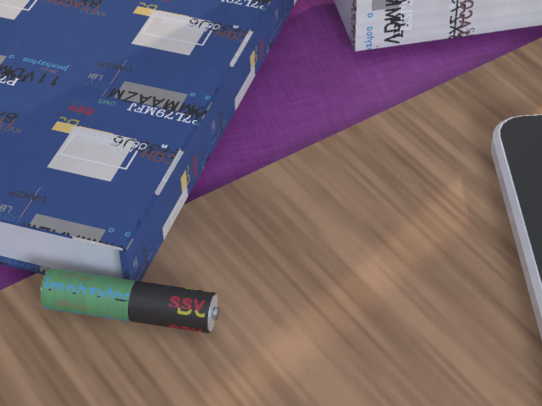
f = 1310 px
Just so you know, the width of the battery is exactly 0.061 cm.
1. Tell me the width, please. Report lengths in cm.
About 1 cm, going by the photo. Is 0.061 cm a typo?
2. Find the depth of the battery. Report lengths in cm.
About 32.9 cm
